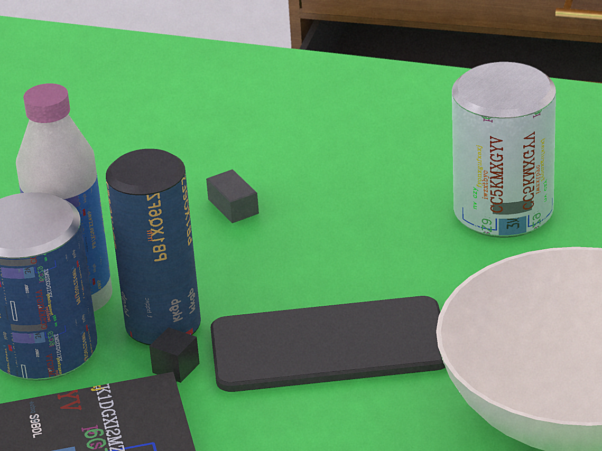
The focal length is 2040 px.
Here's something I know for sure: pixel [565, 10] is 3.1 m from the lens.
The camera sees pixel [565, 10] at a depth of 3.1 m.
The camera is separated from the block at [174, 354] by 1.9 m.
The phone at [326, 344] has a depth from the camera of 1.9 m.
